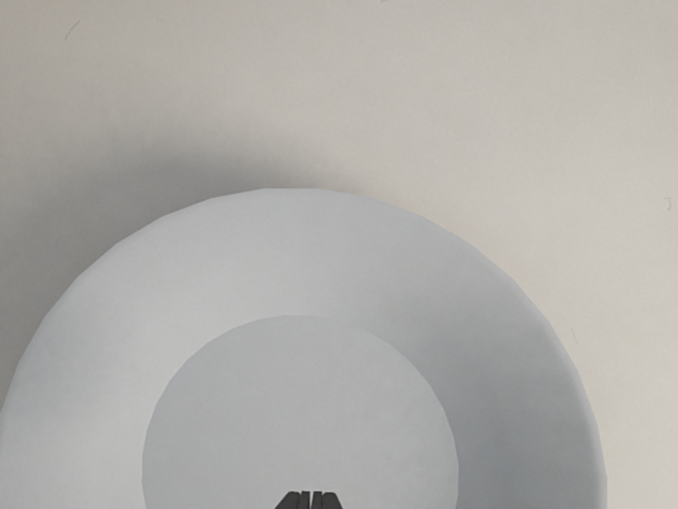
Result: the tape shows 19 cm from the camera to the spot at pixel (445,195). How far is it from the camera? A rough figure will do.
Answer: 19 cm
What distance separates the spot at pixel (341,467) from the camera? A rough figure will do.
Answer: 19 cm
